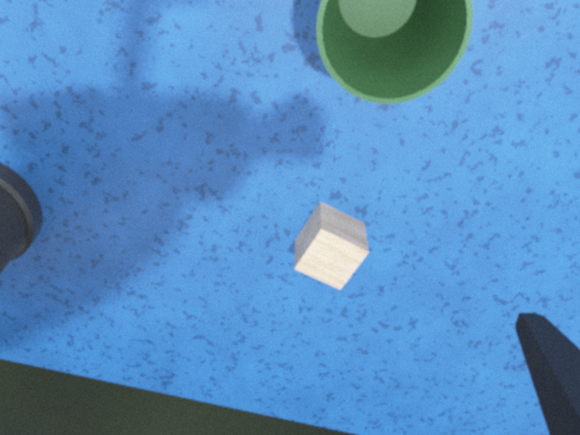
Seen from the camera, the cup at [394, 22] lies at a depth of 36.5 cm.
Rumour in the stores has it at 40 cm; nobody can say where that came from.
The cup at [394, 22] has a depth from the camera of 36.5 cm.
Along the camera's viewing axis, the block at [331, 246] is 41.1 cm out.
